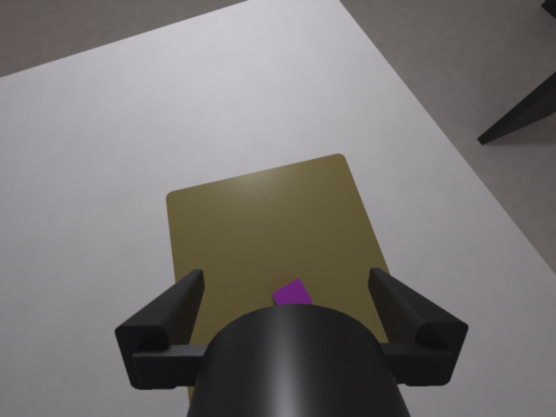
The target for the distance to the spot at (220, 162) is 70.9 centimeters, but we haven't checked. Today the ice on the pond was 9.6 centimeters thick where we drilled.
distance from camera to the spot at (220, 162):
54.7 centimeters
